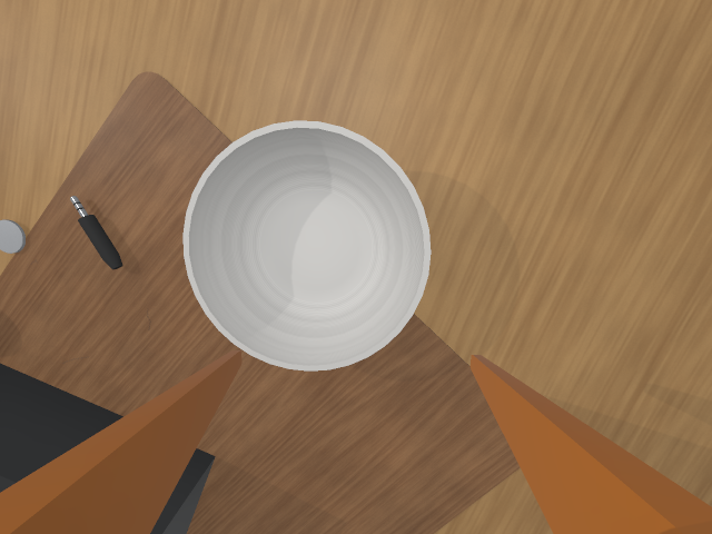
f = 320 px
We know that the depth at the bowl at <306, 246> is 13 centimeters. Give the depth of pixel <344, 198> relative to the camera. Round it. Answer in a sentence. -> The camera is 13 centimeters from pixel <344, 198>.
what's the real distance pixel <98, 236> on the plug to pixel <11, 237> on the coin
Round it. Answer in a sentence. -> I get 5 centimeters.
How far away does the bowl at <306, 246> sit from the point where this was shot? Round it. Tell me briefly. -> 13 centimeters.
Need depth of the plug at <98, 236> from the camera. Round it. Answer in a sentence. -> That's 13 centimeters.
